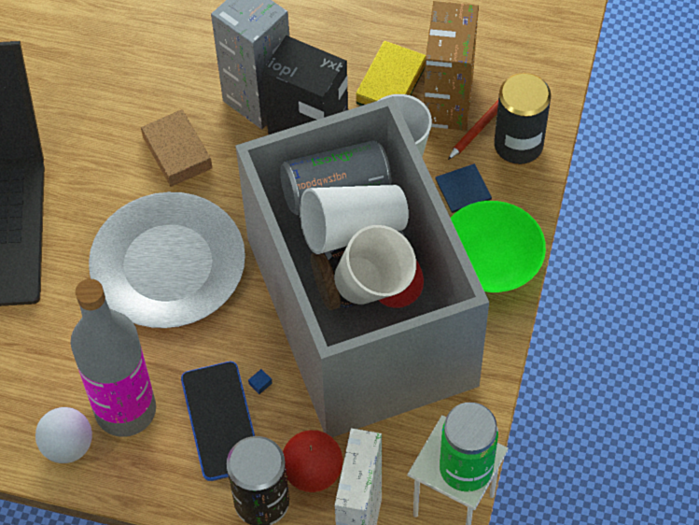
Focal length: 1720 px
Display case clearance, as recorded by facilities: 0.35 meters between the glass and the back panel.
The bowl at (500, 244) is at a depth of 2.22 meters.
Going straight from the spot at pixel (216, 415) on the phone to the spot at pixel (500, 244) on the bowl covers 0.43 meters.
